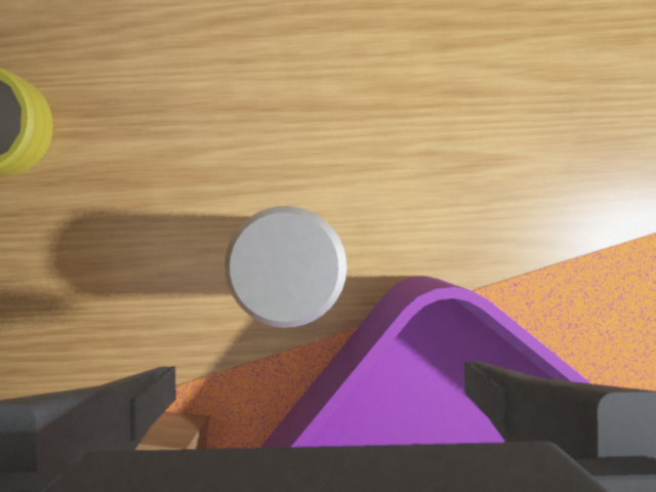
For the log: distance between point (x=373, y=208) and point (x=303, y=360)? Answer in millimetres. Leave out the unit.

147

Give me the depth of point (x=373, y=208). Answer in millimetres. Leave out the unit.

305

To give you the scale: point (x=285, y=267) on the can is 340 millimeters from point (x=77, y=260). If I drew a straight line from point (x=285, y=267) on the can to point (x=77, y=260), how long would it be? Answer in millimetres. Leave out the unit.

340

